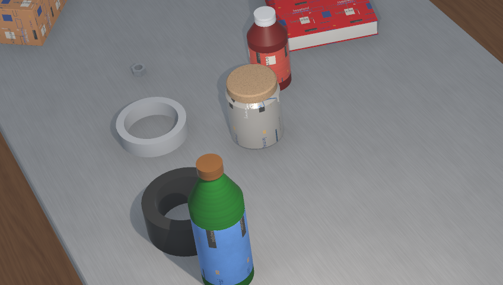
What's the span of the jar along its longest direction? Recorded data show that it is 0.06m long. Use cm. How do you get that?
Physical span = 6.0 cm (as stated)
Answer: 6.0 cm
